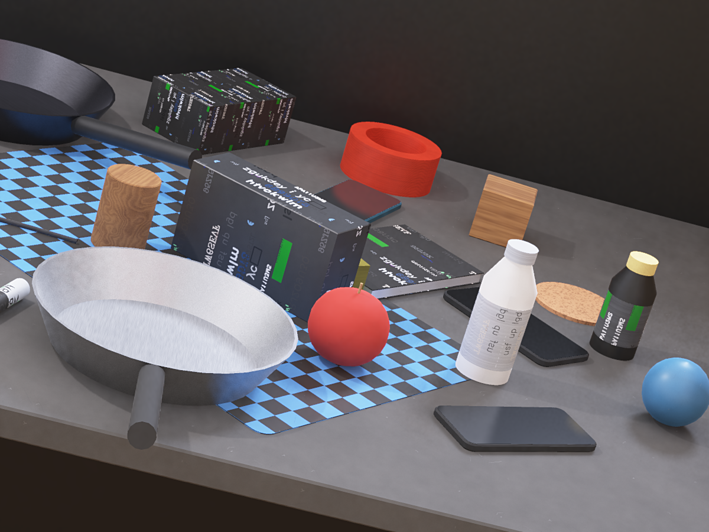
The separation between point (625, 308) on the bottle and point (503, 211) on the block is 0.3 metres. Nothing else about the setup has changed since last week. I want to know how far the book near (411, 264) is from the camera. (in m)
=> About 2.3 metres.
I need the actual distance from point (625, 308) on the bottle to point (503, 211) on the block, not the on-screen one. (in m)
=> 0.3 metres.
